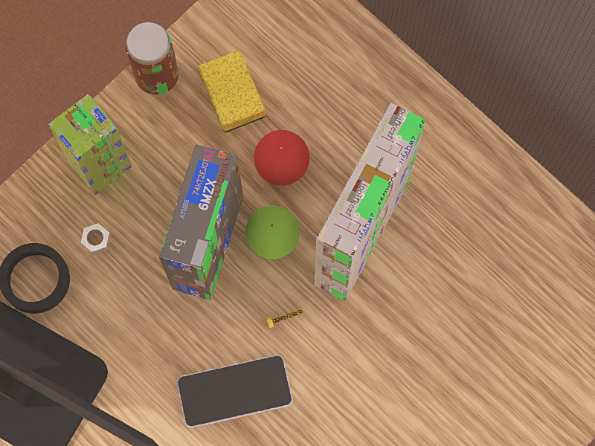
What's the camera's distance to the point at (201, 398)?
Around 2.06 meters.
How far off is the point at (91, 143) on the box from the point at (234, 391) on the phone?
Around 0.41 meters.
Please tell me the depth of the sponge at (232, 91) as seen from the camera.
Around 2.15 meters.
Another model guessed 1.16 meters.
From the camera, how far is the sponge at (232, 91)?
Around 2.15 meters.
